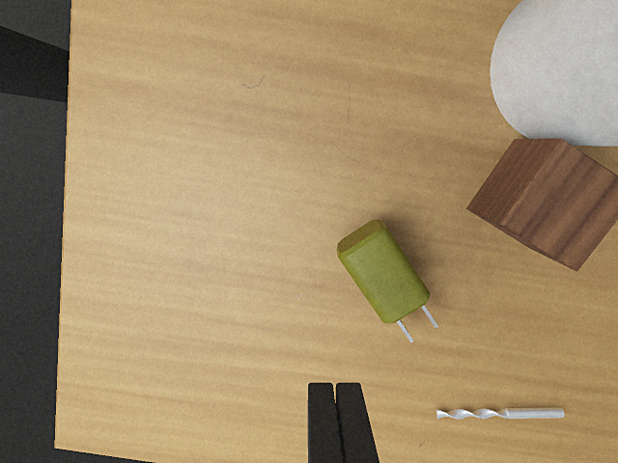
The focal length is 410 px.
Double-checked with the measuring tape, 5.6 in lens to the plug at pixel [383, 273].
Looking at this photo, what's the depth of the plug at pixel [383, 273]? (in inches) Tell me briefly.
According to the information above, 5.6 in.
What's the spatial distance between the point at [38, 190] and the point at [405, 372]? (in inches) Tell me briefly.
36.9 in
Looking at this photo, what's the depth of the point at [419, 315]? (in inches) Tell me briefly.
6.6 in from the camera.
